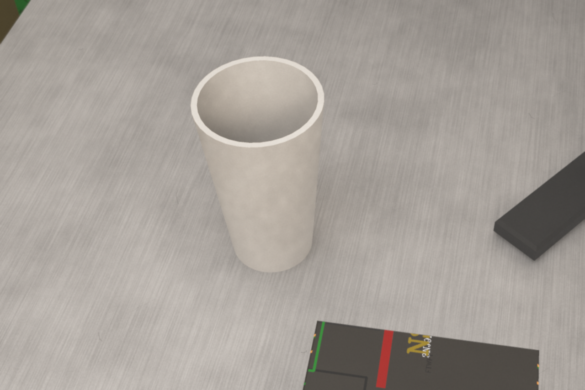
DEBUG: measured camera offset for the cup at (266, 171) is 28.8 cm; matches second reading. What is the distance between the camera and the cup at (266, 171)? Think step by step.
Distance ≈ 28.8 cm, as given
No estimate is needed, so the answer is 28.8 cm.
